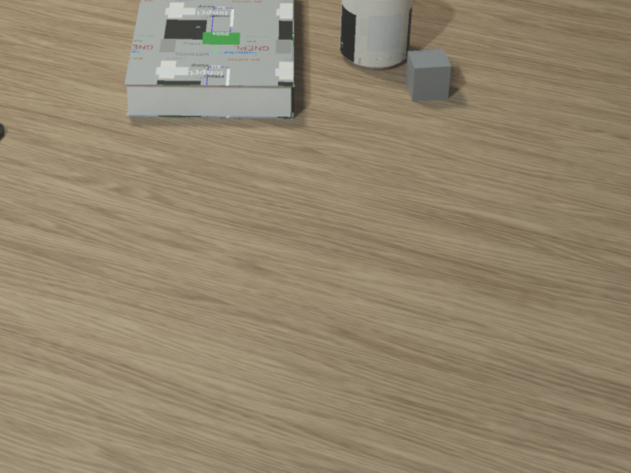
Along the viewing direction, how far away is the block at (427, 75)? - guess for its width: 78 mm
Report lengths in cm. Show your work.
Actual span ≈ 3.7 cm
Edges: (406, 75), (449, 75)
Span in pixels = 449 − 406 = 43 px
Focal length ≈ 1320 px
Depth = focal length × actual span / span in pixels = 1320 × 3.7 / 43 = 113.6 cm
